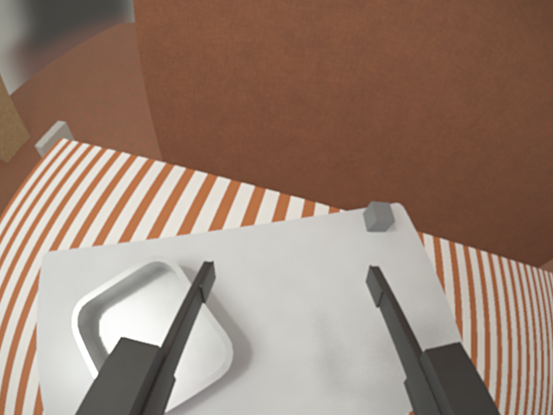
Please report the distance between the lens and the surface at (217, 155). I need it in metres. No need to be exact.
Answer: 0.72 m
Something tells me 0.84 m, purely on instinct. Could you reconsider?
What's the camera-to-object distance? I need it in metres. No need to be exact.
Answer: 0.72 m
